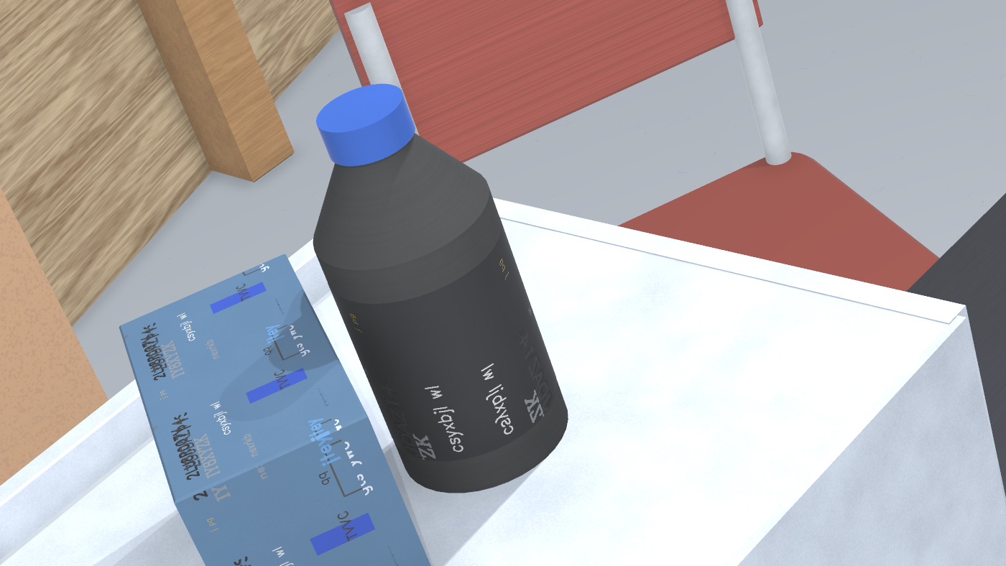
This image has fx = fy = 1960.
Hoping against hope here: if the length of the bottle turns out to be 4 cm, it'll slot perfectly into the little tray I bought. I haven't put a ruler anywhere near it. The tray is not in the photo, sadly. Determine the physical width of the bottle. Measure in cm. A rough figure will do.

6 cm

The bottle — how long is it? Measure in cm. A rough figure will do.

15 cm

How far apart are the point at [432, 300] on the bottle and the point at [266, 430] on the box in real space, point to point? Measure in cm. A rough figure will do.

7 cm

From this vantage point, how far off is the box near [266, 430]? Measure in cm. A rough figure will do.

61 cm

